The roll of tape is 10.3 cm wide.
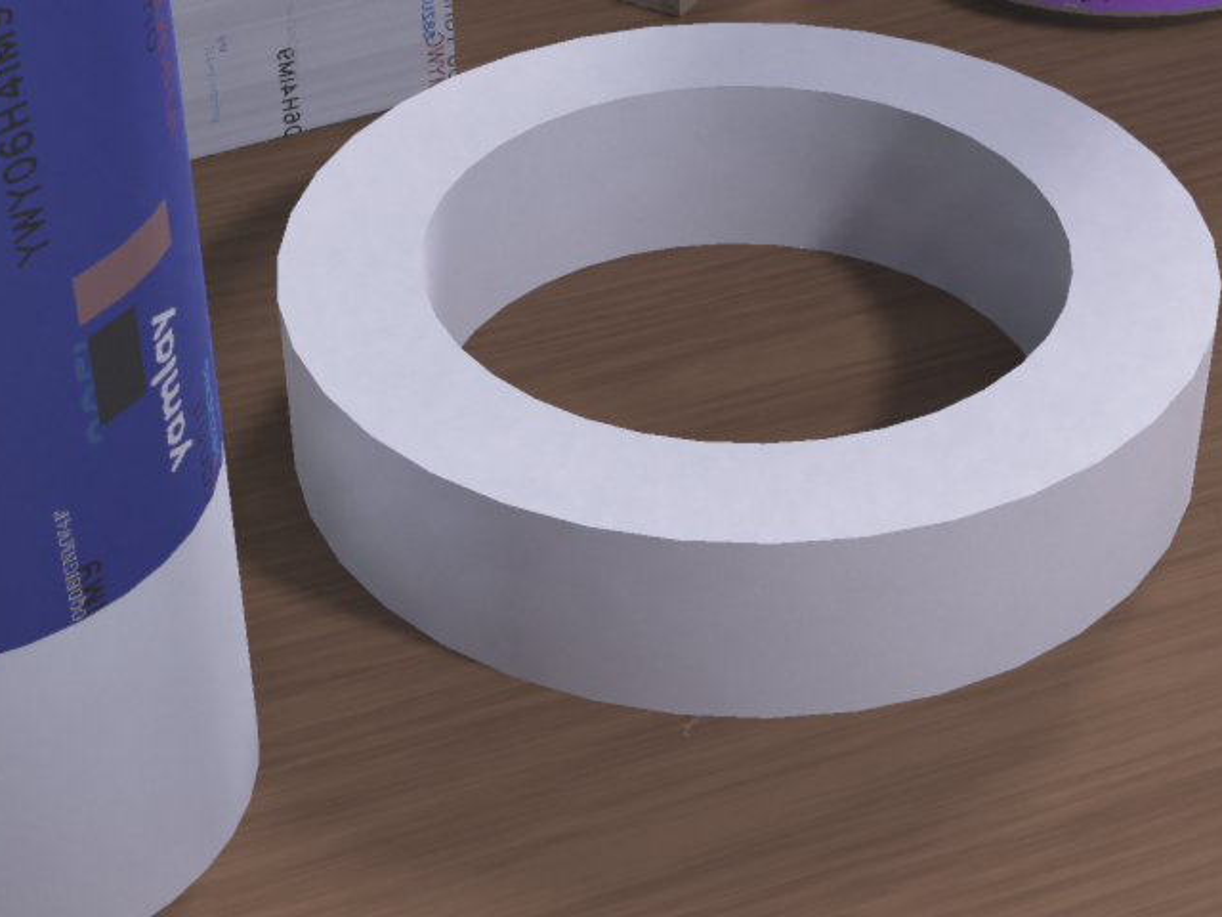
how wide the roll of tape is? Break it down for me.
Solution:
Actual span = 10.3 cm (given)
There's nothing to calculate: the width is 10.3 cm.
